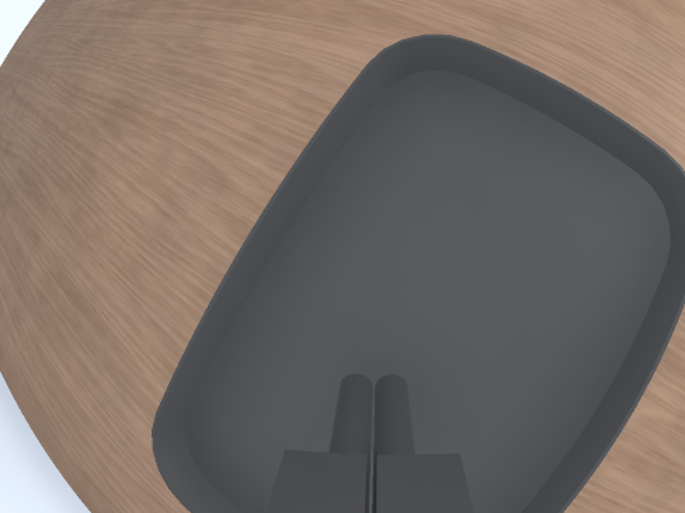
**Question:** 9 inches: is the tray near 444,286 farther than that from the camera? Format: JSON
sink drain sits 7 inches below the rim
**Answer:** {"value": false}

